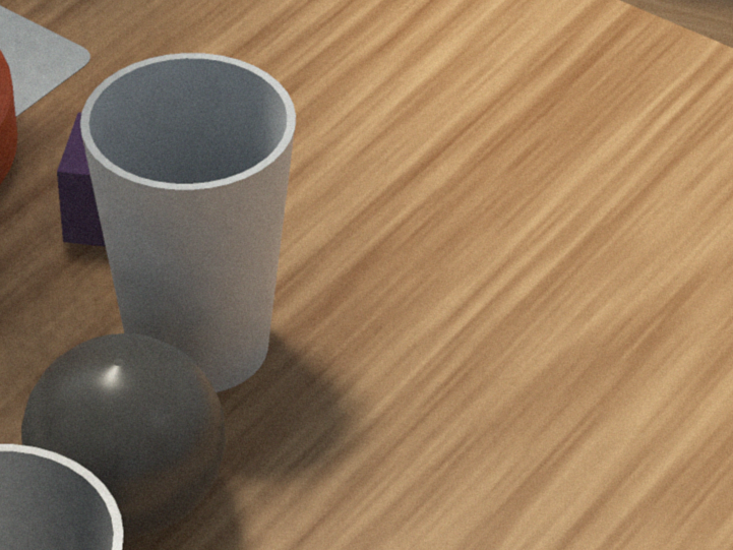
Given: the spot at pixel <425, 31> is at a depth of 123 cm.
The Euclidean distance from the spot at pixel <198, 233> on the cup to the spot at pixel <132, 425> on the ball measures 8 cm.
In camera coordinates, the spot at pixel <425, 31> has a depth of 123 cm.
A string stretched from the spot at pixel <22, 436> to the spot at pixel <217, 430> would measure 7 cm.
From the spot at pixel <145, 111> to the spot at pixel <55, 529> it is 17 cm.
